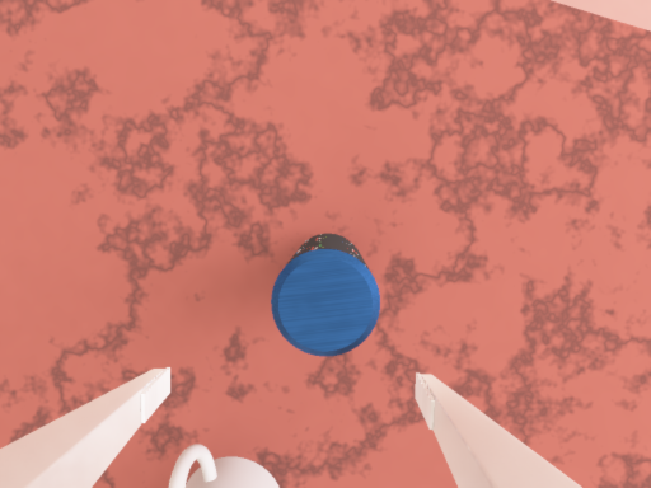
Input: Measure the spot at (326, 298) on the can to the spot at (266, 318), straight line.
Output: 14.9 cm
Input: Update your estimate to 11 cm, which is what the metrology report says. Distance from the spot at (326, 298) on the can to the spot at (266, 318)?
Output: 11 cm
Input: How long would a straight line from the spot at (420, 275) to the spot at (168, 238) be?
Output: 14.4 cm
